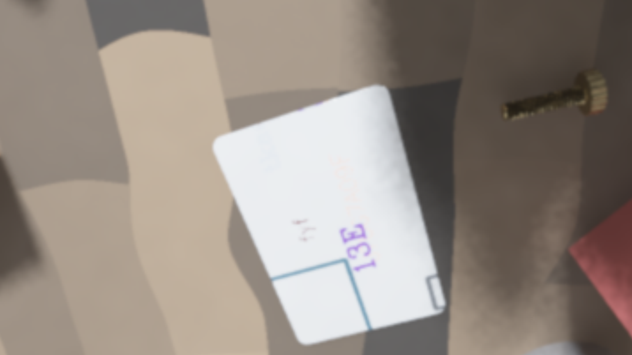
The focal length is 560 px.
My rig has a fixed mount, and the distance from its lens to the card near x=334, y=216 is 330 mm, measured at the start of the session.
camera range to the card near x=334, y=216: 330 mm
